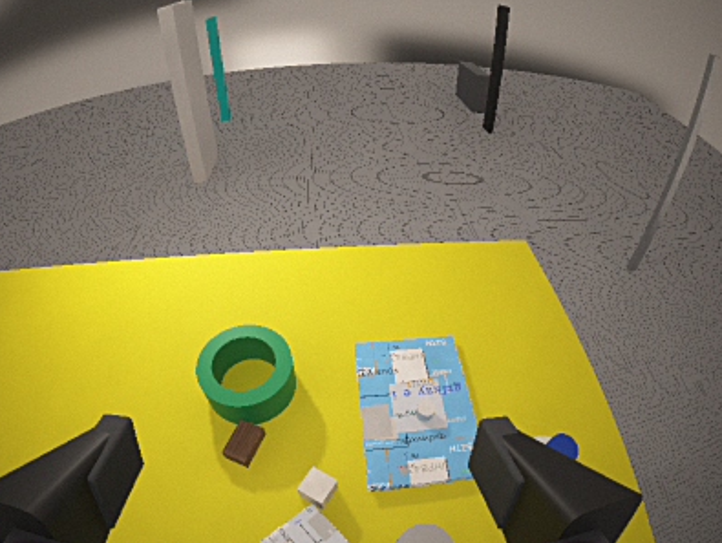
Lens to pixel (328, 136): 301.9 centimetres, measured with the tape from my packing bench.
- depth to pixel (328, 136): 301.9 centimetres.
